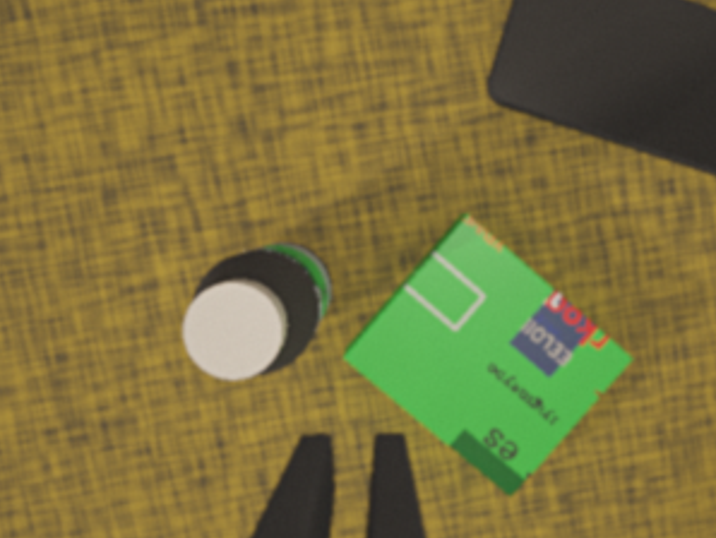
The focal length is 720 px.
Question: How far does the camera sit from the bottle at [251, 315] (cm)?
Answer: 22.5 cm.

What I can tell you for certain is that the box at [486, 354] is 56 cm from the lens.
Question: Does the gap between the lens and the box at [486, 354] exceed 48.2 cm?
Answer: Yes.

